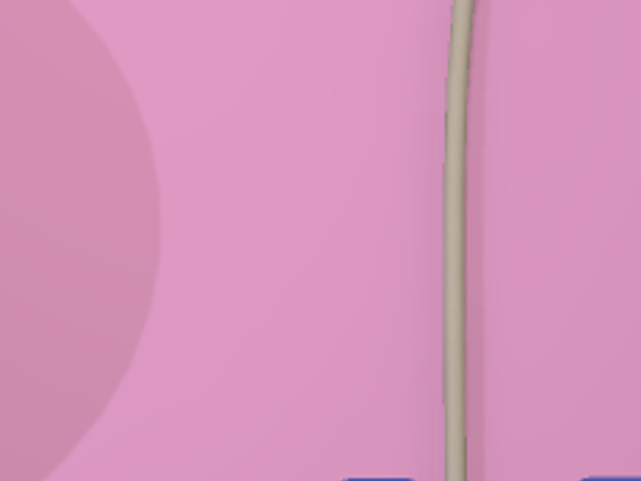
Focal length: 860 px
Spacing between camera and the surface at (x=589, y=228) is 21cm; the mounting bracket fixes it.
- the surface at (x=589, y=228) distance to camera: 21cm
